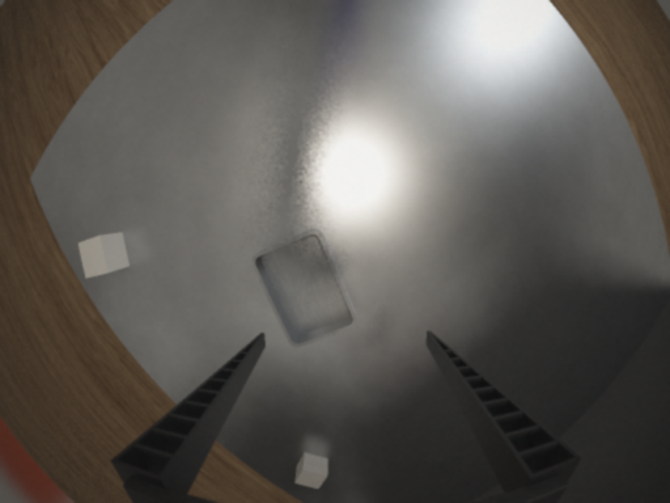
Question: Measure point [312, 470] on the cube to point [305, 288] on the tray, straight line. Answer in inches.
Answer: 9.6 inches.

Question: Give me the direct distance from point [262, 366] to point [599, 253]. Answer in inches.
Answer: 19.1 inches.

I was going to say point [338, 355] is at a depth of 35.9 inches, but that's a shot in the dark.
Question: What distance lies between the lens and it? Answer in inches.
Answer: 12.4 inches.

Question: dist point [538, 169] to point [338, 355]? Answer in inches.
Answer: 12.8 inches.

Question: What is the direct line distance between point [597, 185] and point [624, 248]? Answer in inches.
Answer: 4.9 inches.

